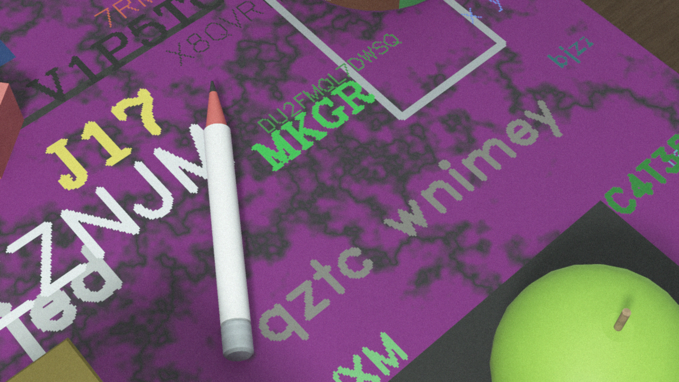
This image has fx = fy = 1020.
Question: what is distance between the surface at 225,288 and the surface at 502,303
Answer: Roughly 9.9 centimeters.

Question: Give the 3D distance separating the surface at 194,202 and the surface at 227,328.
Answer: Roughly 5.9 centimeters.

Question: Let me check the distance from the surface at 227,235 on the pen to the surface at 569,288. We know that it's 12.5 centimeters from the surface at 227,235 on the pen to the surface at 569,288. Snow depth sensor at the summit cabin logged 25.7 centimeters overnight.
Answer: 12.5 centimeters.

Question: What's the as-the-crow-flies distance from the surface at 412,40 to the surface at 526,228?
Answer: Roughly 9.9 centimeters.

